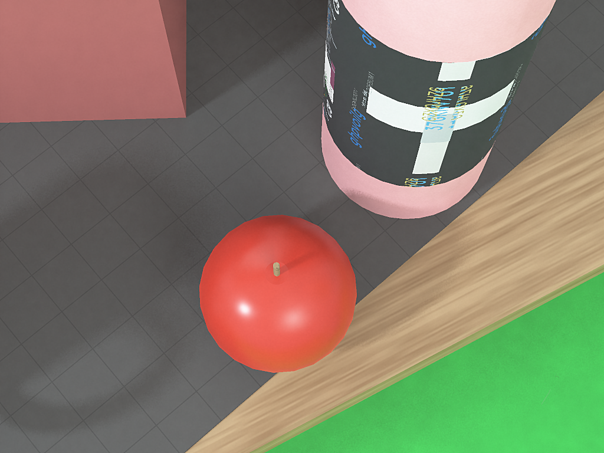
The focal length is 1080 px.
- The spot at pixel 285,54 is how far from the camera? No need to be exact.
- 51 centimetres
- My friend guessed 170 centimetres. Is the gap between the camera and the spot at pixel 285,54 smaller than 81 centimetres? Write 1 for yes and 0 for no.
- 1
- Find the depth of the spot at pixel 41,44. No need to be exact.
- 43 centimetres
